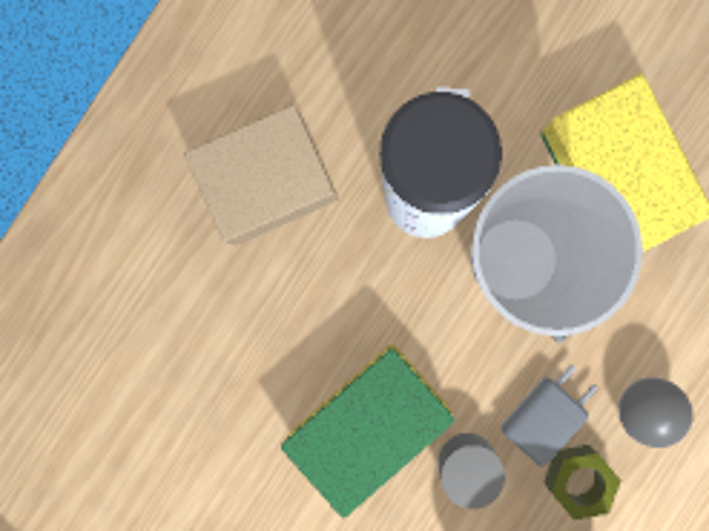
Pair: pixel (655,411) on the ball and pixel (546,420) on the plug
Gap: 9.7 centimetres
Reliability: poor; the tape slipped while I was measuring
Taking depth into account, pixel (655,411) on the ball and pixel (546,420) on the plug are 6.3 centimetres apart.
